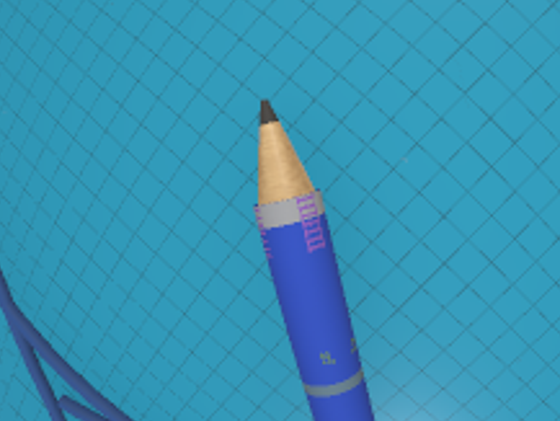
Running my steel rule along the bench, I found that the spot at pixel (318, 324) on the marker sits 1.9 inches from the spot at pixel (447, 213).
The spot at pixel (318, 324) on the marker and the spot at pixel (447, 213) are 1.9 inches apart.
